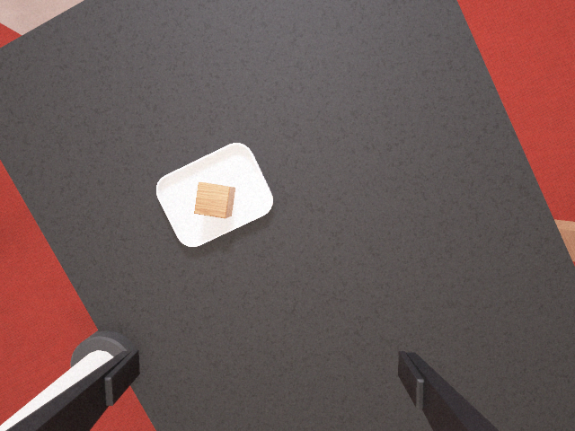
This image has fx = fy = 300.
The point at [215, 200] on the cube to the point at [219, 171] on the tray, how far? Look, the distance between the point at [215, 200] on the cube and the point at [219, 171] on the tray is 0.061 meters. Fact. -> 0.061 meters.
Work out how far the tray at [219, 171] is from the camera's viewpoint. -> About 0.446 meters.
